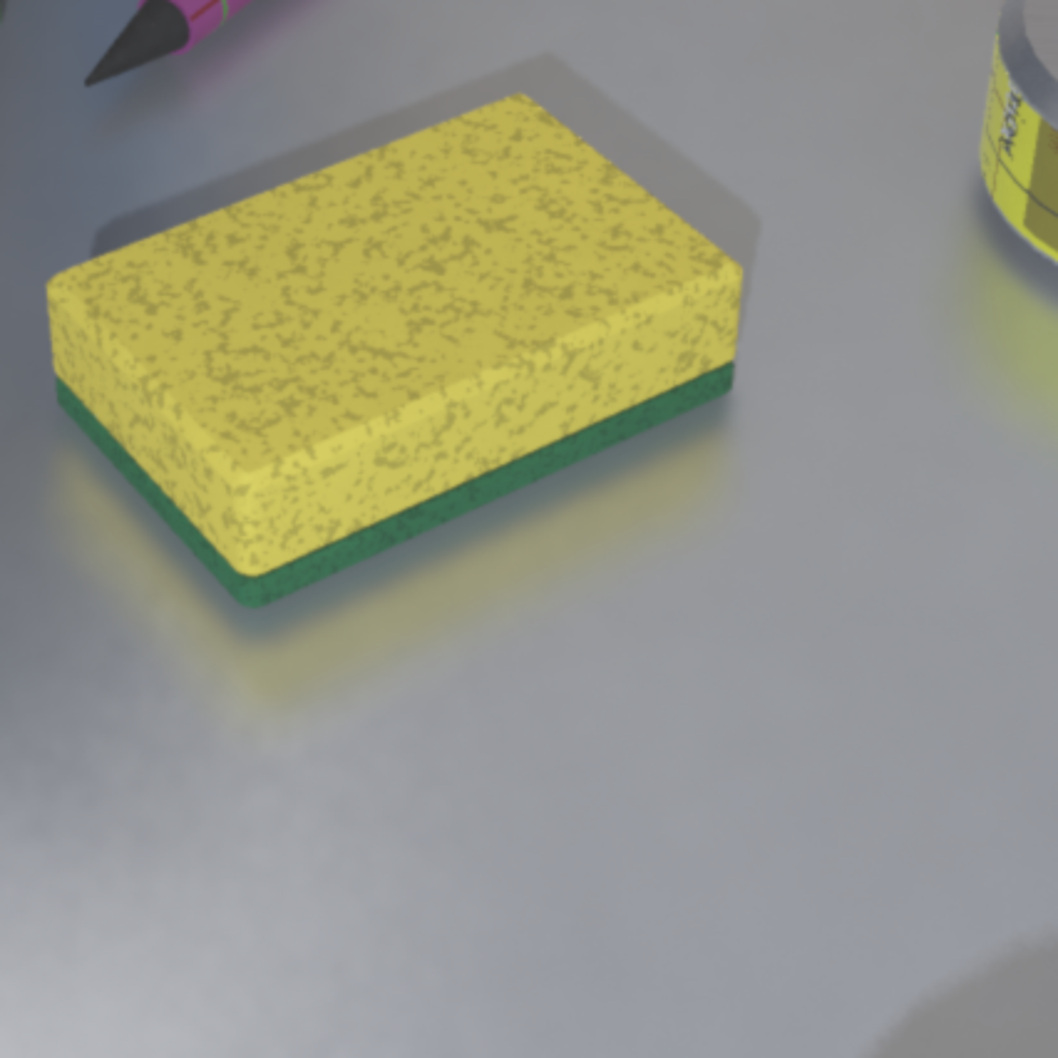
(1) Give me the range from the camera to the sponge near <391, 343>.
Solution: 18.6 in
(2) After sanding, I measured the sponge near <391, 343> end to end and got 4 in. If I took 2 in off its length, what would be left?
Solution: 2 in
